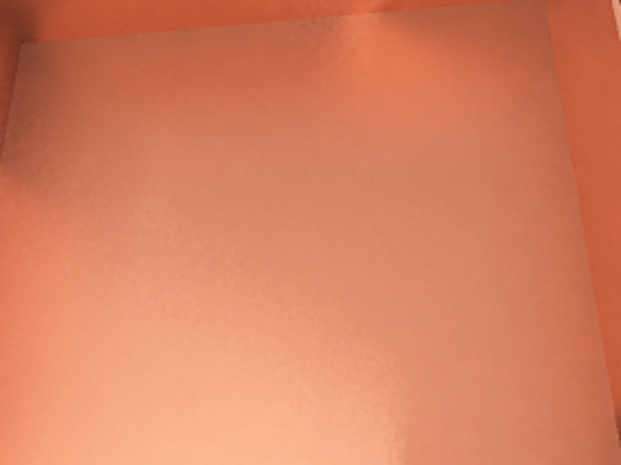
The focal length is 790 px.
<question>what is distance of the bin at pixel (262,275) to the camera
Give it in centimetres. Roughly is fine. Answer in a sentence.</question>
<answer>Measured from the camera, the bin at pixel (262,275) is 31 centimeters away.</answer>
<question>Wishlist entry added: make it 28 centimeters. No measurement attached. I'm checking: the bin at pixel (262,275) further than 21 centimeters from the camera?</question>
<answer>yes</answer>
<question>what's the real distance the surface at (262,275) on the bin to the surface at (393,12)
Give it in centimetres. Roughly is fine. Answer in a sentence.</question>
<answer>Between the surface at (262,275) on the bin and the surface at (393,12), the distance is 14 centimeters.</answer>
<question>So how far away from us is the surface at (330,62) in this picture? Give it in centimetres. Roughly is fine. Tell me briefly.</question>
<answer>The depth of the surface at (330,62) is 35 centimeters.</answer>
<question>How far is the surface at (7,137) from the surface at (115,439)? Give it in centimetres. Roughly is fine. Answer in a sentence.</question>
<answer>As the crow flies, the surface at (7,137) to the surface at (115,439) is 15 centimeters.</answer>
